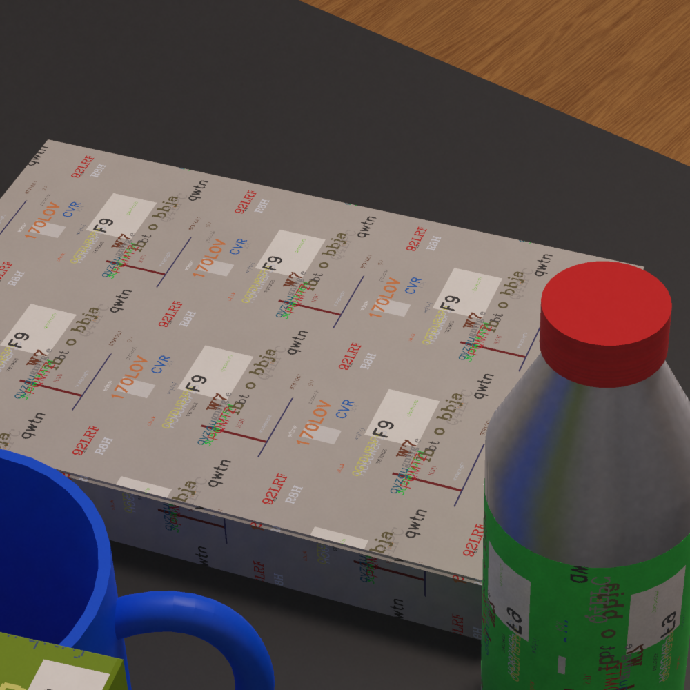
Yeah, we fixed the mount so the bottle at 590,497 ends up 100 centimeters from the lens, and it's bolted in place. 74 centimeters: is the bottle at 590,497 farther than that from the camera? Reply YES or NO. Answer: YES
